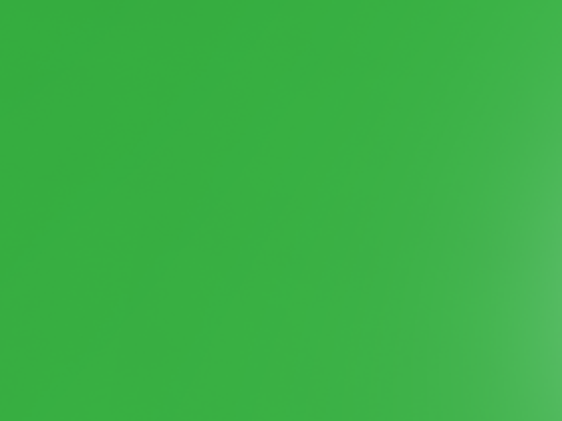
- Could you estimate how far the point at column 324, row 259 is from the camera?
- 22.6 centimeters
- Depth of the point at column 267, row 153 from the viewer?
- 24.2 centimeters
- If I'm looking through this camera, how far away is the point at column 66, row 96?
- 25.1 centimeters
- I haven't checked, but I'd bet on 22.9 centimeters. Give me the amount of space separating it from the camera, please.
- 25.1 centimeters
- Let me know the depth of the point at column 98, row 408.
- 21 centimeters
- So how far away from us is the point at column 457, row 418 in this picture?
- 20.6 centimeters
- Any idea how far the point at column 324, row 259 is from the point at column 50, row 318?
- 5 centimeters
